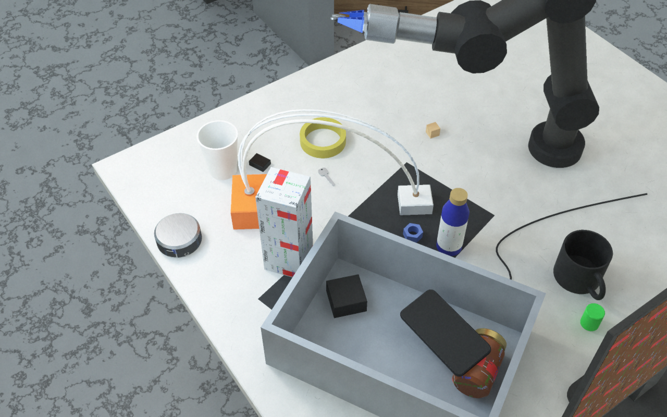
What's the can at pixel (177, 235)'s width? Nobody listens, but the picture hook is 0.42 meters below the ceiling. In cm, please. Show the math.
Depth ~ 142.6 cm
Edges: (156, 242), (200, 228)
Span in the image = sqrt((200 - 156)**2 + (242 - 228)**2) = 46 px
Focal length ~ 770 px
Actual span = depth * span in the image / focal length = 142.6 * 46 / 770 = 8.5 cm
